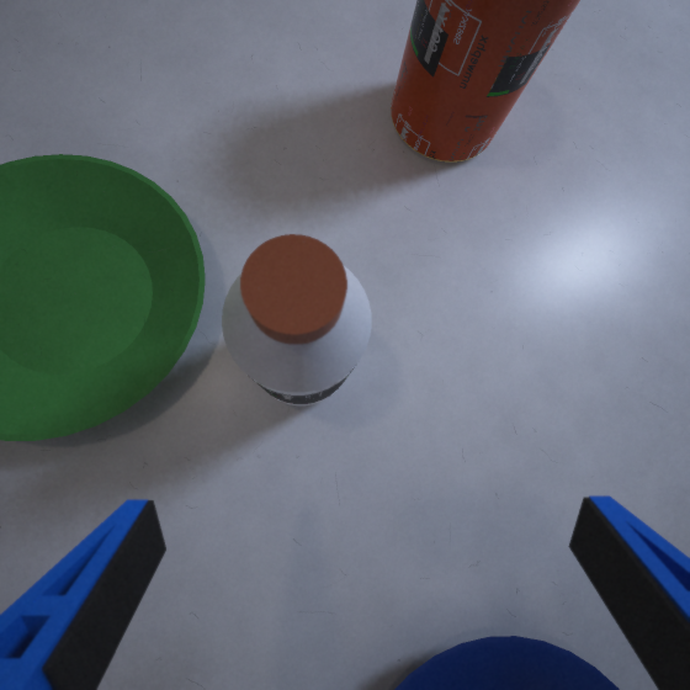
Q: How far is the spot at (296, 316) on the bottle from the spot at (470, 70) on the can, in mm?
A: Estimated: 172 mm.
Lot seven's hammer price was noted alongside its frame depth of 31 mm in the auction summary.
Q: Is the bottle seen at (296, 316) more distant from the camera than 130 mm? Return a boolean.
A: false
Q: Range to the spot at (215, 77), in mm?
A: Around 252 mm.
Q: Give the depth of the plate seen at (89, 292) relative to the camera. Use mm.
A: About 209 mm.
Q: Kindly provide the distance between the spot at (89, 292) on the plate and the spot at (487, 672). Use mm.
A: approx 282 mm
